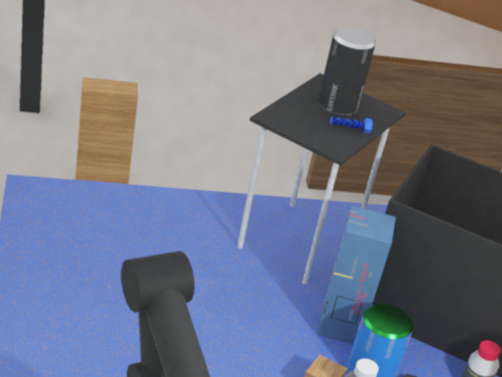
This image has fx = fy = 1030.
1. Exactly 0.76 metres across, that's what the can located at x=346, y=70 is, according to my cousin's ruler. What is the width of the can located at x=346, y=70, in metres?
That 0.76 metres doesn't fit this picture. I'd estimate 0.06 metres.
